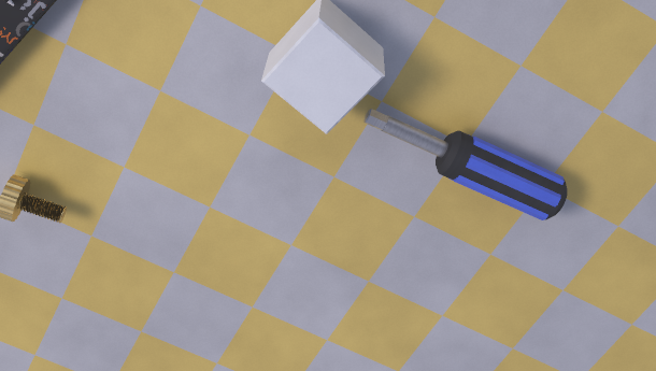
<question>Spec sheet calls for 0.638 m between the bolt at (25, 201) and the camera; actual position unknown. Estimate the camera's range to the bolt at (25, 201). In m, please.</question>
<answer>The bolt at (25, 201) sits 0.429 m from the camera.</answer>
